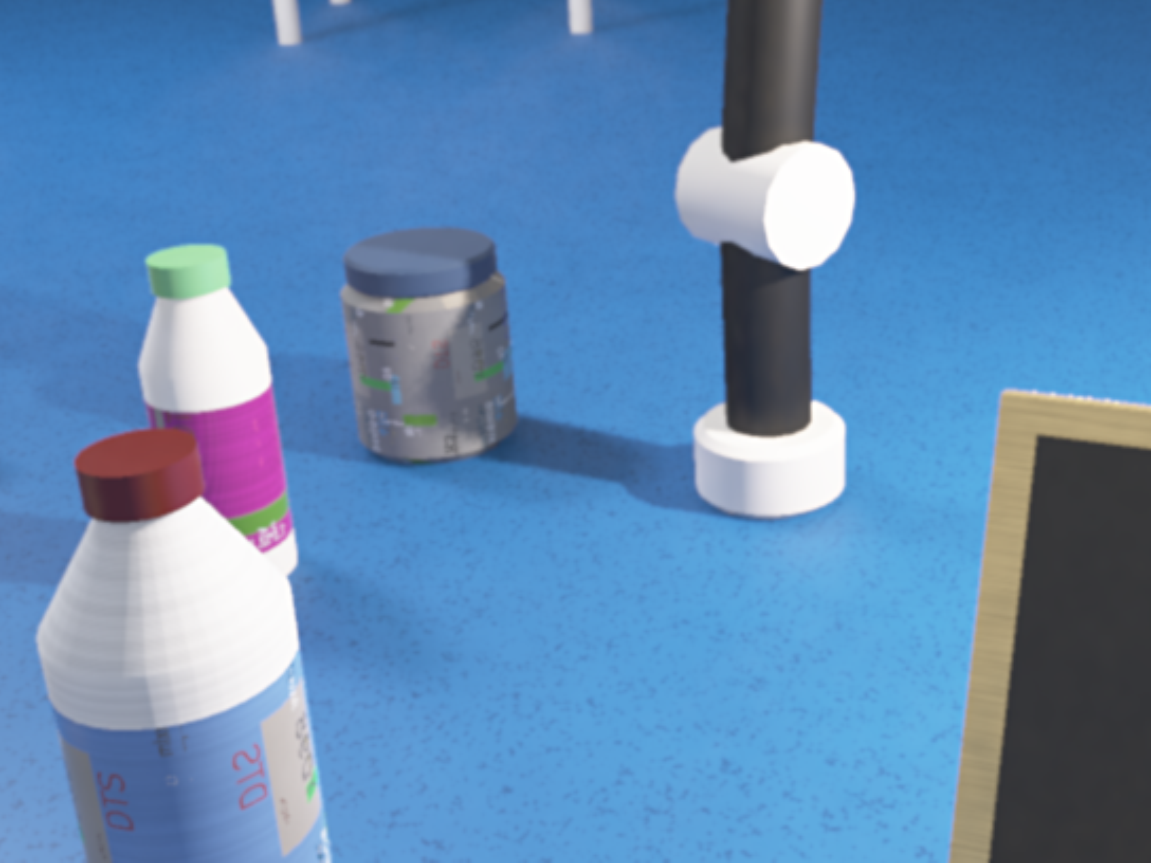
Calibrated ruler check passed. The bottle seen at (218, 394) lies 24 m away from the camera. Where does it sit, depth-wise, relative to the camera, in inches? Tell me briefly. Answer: About 23.6 inches, going by the photo. Is 24 m a typo?
